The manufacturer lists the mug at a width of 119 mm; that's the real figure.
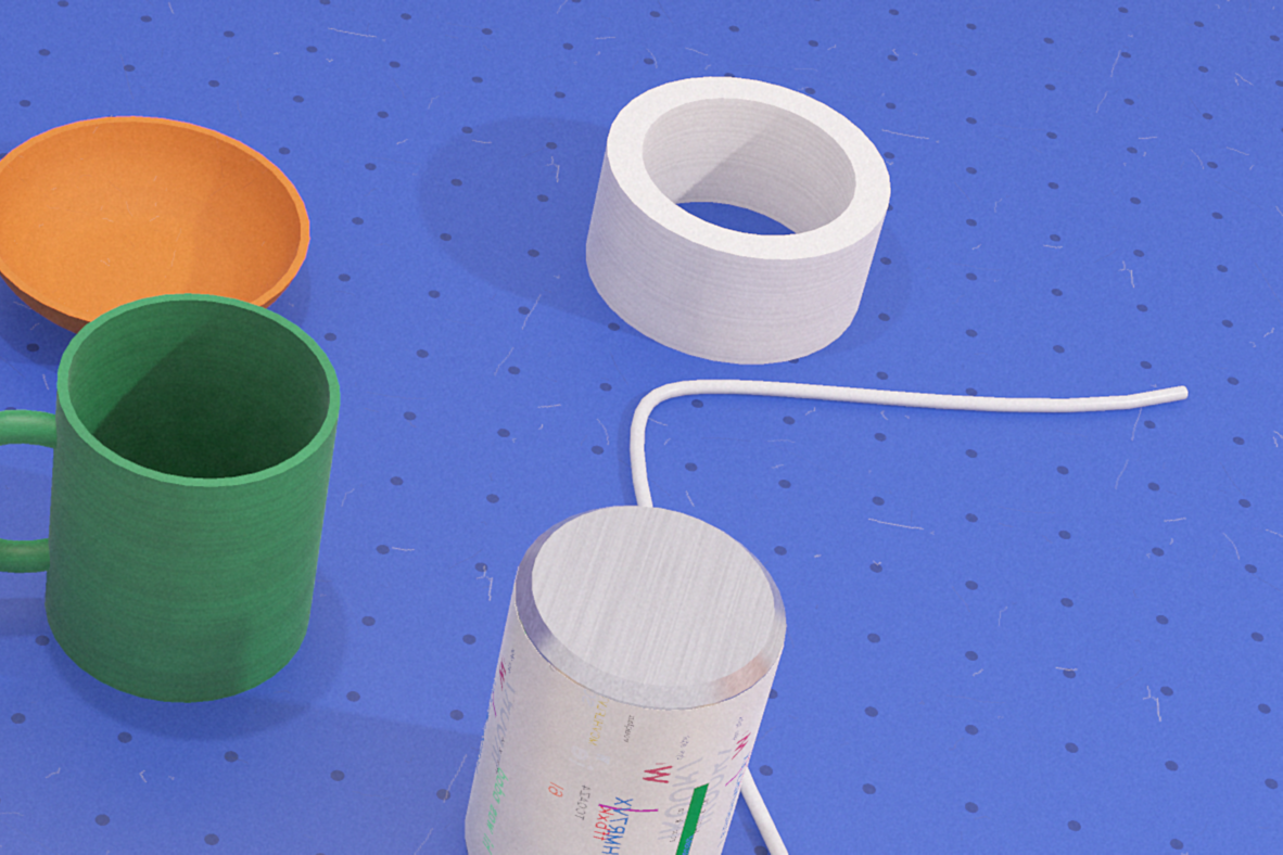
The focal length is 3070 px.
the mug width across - 119 mm
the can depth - 801 mm
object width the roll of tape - 98 mm
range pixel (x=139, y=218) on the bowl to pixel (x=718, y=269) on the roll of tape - 203 mm
